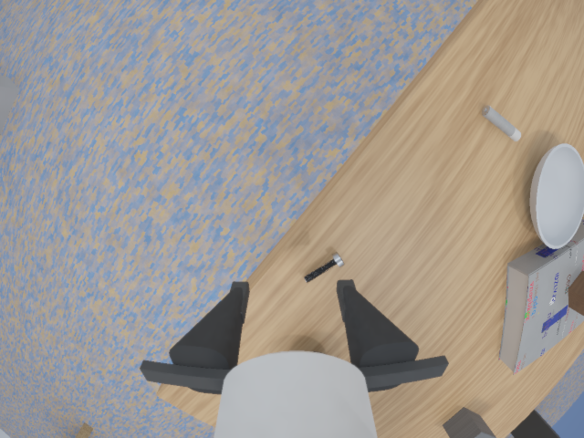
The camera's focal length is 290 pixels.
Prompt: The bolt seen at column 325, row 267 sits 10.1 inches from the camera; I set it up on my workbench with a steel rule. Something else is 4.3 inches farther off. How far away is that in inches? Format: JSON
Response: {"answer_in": 14.4}

